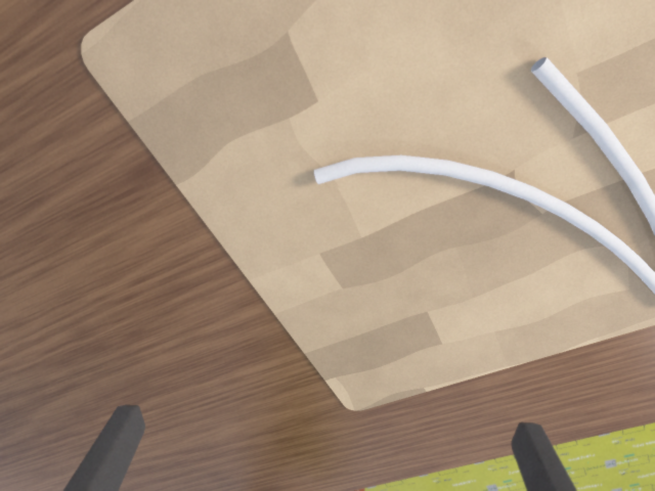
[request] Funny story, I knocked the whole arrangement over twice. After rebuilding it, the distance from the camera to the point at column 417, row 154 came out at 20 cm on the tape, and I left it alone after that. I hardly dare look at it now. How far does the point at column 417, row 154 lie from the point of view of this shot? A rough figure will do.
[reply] 20 cm.
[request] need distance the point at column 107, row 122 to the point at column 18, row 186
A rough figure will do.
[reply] Approx. 7 cm.
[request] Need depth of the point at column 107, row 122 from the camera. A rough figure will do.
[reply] Approx. 20 cm.
